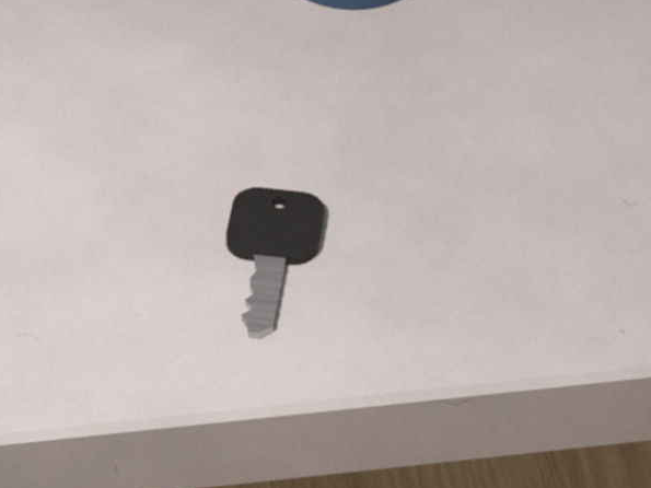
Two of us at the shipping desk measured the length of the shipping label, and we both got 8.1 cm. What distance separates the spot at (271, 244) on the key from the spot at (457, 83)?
Roughly 8.3 cm in a straight line.

